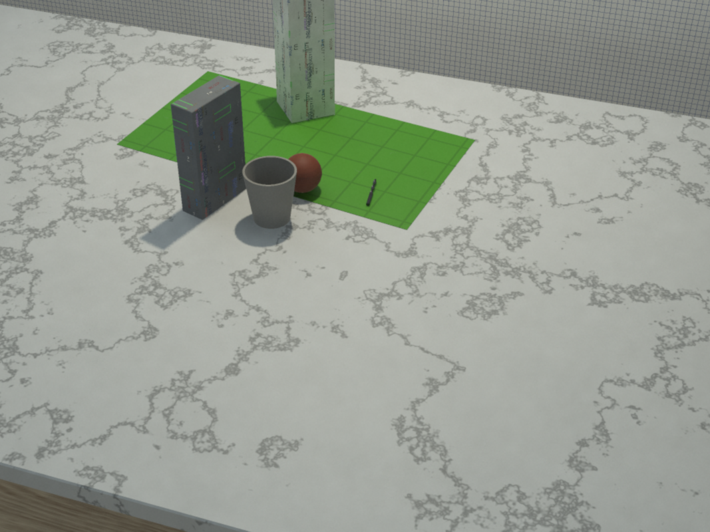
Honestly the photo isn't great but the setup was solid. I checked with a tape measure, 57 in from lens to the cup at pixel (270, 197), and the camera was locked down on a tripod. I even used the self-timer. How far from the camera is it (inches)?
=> That's given as 57 in.
